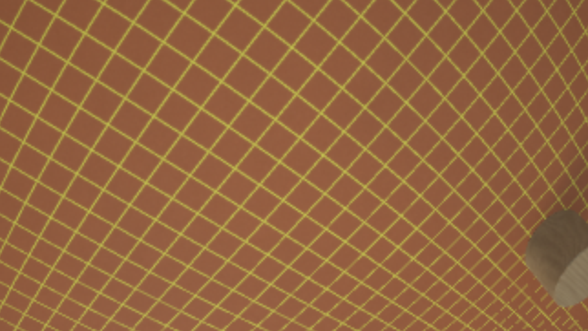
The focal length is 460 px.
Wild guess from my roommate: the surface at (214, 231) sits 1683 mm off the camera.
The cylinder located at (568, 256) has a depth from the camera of 179 mm.
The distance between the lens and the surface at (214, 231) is 167 mm.
